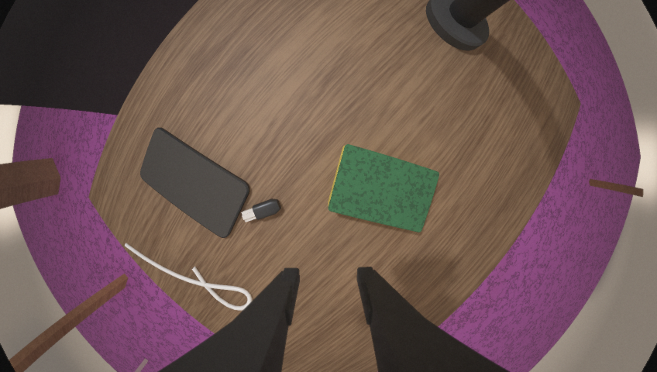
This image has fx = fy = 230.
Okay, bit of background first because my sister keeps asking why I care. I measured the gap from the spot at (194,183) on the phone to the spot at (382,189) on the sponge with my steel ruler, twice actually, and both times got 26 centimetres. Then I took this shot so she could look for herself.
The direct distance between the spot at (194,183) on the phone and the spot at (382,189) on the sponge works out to 26 centimetres.
